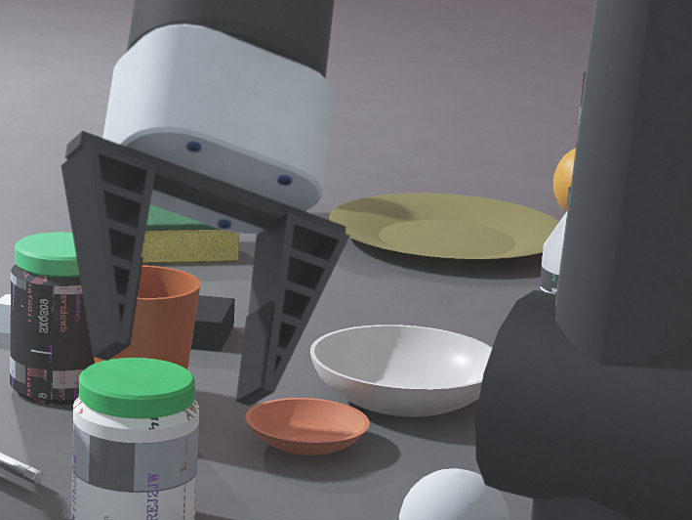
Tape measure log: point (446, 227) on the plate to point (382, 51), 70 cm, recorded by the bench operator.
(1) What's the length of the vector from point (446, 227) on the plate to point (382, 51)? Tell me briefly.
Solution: It comes to 70 cm.
